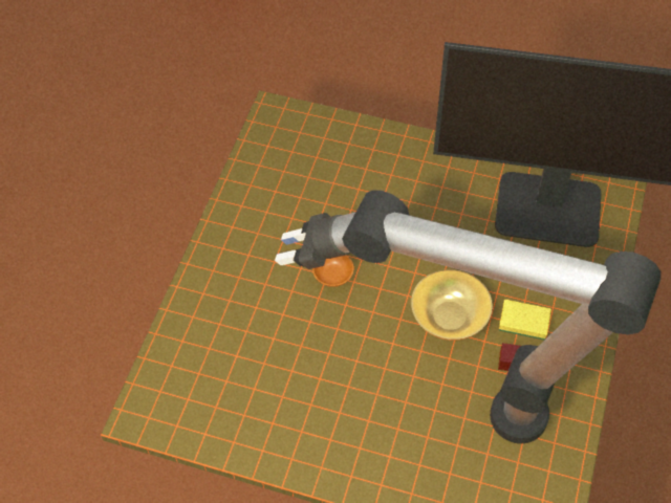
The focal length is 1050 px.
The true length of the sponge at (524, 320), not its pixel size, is 9 centimeters.
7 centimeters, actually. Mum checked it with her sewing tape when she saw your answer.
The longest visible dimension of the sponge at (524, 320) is 7 centimeters.
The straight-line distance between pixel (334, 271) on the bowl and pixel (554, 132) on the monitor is 40 centimeters.
